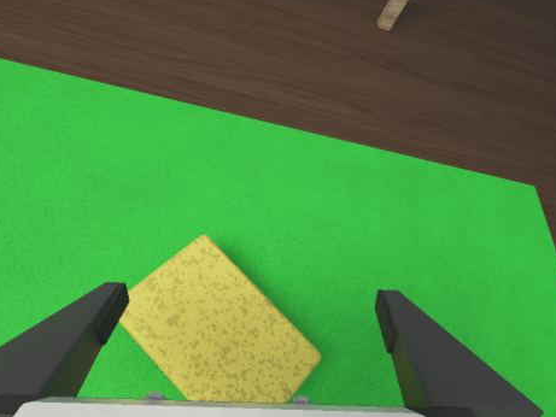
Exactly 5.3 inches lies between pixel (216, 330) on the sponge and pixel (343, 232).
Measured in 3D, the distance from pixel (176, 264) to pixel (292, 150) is 6 inches.
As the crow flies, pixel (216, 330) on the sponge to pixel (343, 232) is 5.3 inches.
